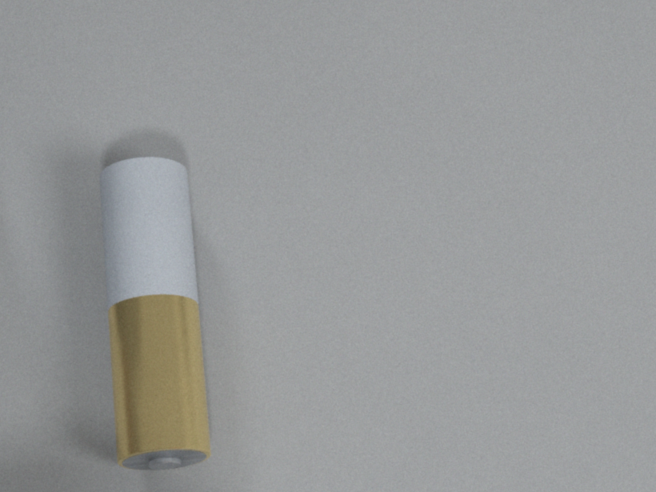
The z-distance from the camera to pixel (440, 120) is 0.371 m.
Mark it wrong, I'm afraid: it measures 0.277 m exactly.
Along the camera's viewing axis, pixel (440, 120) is 0.277 m out.
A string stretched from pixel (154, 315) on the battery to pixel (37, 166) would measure 0.045 m.
